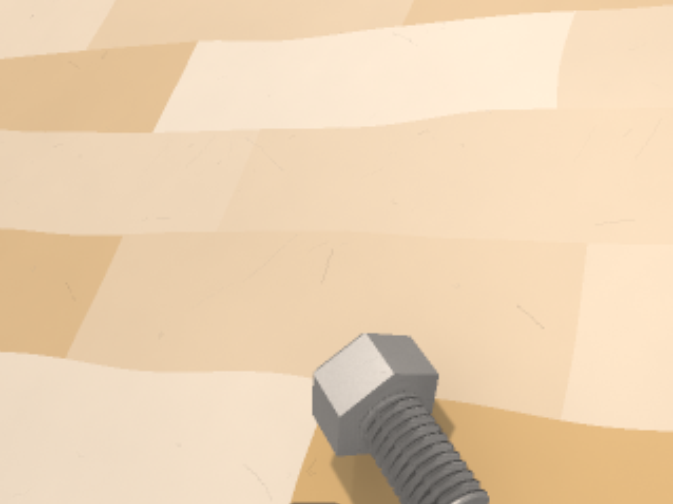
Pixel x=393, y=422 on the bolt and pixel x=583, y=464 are 53mm apart.
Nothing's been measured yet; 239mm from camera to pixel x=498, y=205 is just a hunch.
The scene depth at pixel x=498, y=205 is 252mm.
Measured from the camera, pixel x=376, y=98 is 306mm away.
